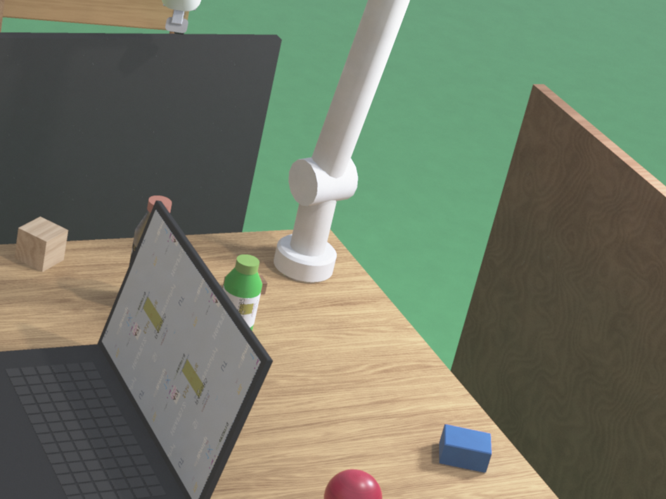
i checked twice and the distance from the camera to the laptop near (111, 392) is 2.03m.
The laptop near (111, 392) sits 2.03m from the camera.
